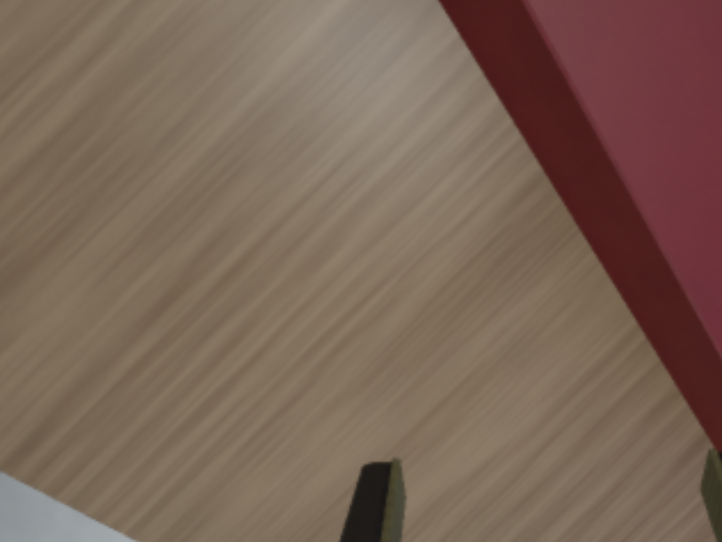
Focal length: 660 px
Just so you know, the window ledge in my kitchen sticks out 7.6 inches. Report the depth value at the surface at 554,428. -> 9 inches
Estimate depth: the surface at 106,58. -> 6.9 inches
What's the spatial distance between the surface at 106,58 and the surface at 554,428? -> 7 inches
